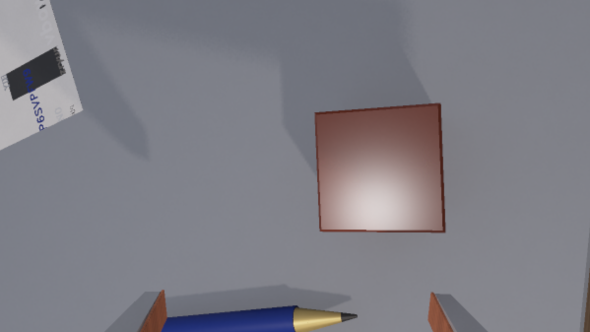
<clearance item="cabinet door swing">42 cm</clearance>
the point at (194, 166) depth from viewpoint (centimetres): 22
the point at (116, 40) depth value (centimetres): 23
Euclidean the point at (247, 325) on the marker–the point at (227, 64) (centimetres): 12
